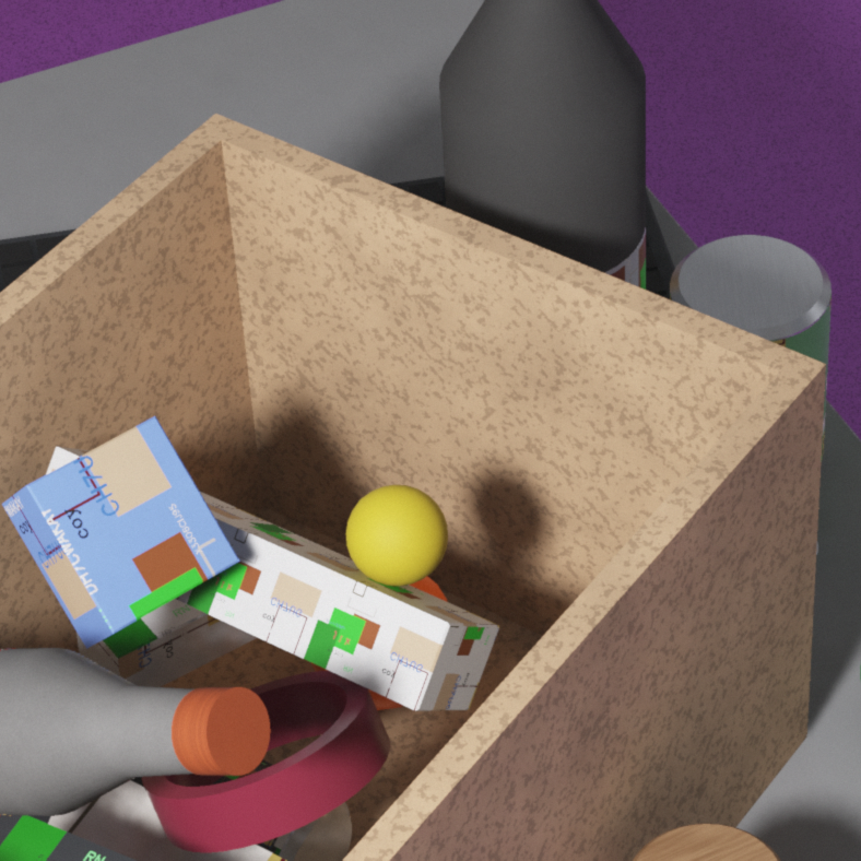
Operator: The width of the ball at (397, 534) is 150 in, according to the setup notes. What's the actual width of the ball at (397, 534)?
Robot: 150 in can't be right. It looks like about 1.5 in.
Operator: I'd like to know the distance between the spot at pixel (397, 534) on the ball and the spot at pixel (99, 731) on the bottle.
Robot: around 6.7 in
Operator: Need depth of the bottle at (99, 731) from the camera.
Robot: around 43.4 in
